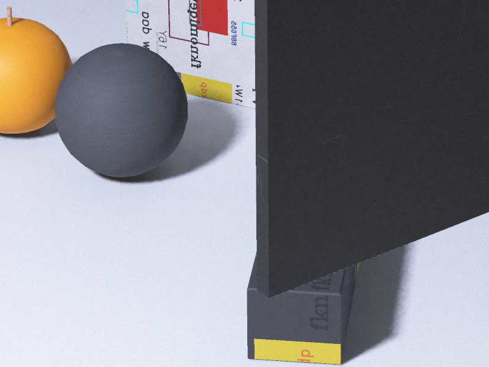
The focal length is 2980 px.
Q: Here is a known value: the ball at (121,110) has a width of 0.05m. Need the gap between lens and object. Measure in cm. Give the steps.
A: Actual size = 5.0 cm, as given
Edge pixels: (74, 157), (168, 63)
Apparent size = sqrt((168 - 74)**2 + (157 - 63)**2) = 133 px
Depth = focal length * actual size / apparent size = 2980 * 5.0 / 133 = 112.0 cm
